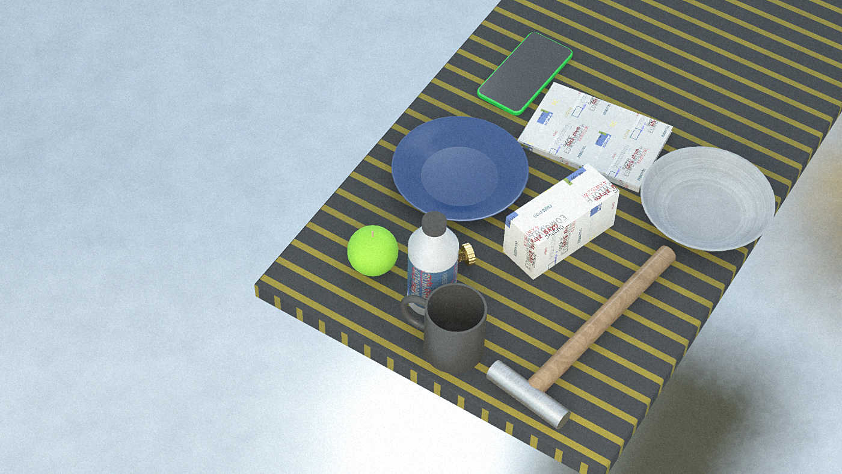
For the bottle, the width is 0.06 m.
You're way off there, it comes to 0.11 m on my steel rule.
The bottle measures 0.11 m across.
